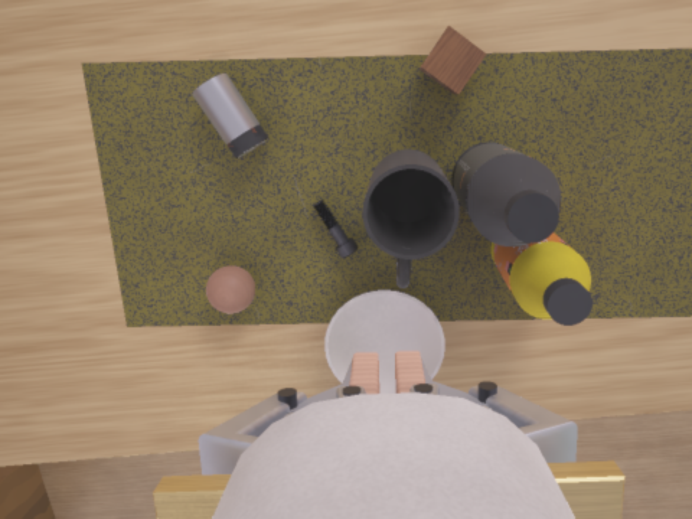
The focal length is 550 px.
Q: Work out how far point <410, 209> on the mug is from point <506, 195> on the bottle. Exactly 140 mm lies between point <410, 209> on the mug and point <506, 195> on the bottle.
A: 140 mm
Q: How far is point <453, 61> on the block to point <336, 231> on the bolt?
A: 151 mm
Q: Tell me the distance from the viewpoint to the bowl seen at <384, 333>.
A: 461 mm
